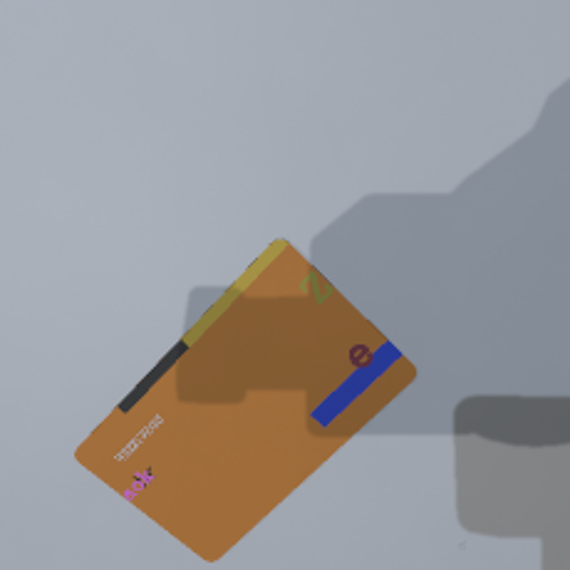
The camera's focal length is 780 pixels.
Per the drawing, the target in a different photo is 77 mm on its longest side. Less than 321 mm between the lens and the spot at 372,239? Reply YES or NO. YES.
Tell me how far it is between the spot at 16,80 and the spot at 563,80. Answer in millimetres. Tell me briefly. Straight line: 130 mm.
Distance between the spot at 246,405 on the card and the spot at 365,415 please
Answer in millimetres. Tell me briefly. That's roughly 33 mm.
